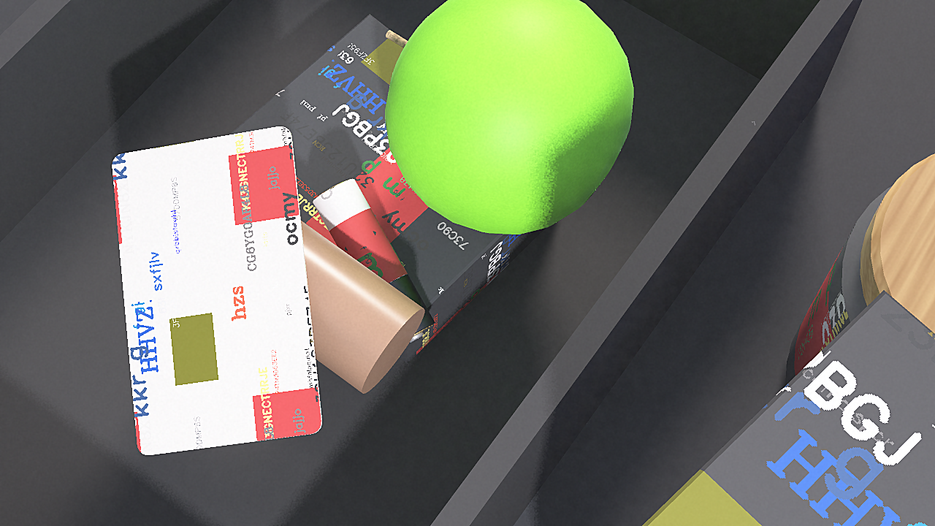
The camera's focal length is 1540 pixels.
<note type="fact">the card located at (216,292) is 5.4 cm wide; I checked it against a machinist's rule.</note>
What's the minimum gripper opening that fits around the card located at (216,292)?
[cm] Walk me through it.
Physical size: about 5.4 cm (given)
So the width is 5.4 cm.
